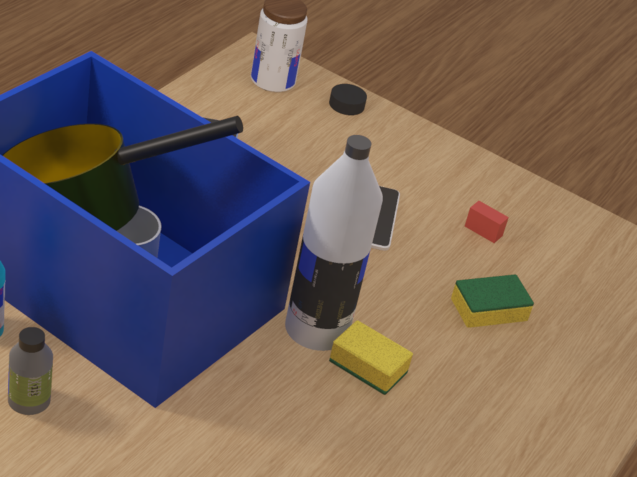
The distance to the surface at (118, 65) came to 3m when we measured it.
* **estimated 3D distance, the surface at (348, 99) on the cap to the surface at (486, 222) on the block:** 0.3m
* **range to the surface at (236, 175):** 1.56m
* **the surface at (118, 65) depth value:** 3m
